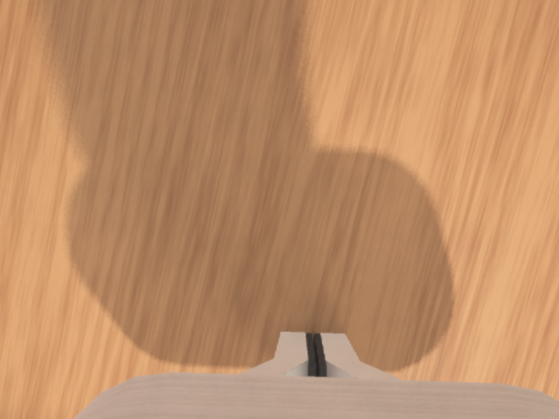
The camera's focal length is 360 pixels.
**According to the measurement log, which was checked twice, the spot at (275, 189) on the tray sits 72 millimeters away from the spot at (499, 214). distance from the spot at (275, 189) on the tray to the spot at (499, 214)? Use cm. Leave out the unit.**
7.2

